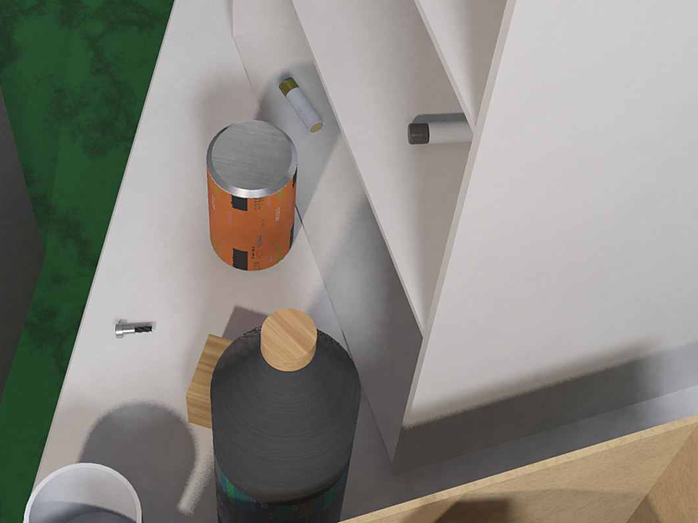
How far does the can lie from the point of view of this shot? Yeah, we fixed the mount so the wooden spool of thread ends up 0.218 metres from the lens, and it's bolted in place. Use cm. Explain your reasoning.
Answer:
Real size ≈ 6.4 cm
Opposite edges: (208, 195), (295, 195)
Size in the image = 295 - 208 = 87 px
Focal length ≈ 1480 px
Depth = focal length · real size / size in the image = 1480 · 6.4 / 87 = 108.9 cm
